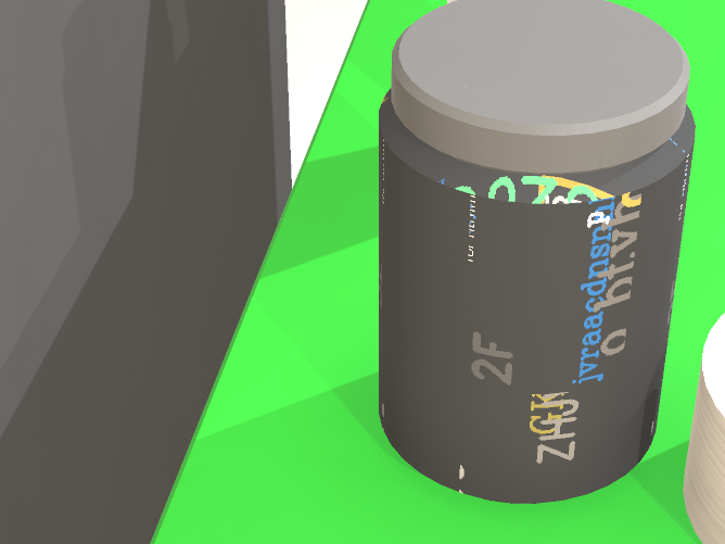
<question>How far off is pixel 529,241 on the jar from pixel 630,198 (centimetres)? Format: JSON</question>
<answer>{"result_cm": 2.8}</answer>
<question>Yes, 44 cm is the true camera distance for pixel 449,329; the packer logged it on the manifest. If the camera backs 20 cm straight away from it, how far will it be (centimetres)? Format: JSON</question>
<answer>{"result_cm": 64}</answer>
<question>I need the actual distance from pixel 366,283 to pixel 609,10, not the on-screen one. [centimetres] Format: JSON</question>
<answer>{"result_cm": 15.5}</answer>
